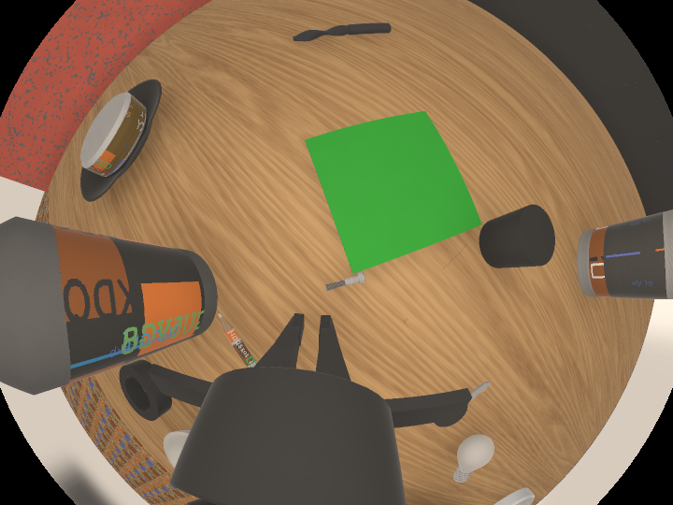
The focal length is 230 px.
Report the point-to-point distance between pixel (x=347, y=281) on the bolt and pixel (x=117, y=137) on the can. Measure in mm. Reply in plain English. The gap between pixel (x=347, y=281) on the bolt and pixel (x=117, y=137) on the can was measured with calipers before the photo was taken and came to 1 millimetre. About 226 millimetres, going by the photo. Is 1 millimetre a typo?
